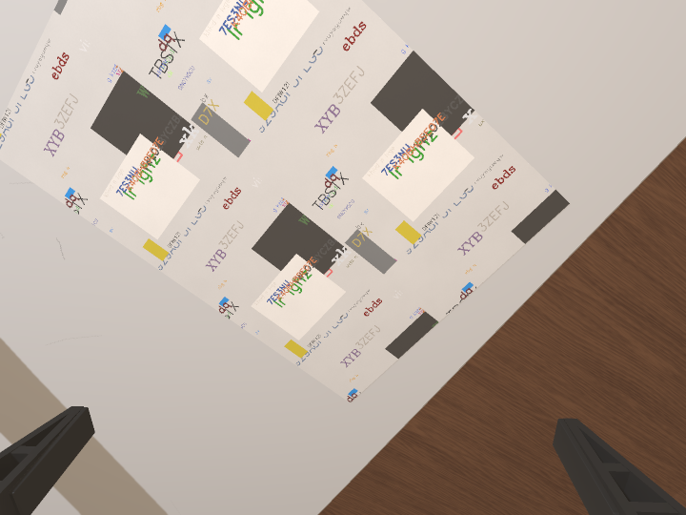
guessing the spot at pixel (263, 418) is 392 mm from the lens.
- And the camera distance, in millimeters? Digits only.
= 342
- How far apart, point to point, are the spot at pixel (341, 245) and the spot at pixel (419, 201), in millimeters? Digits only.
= 58
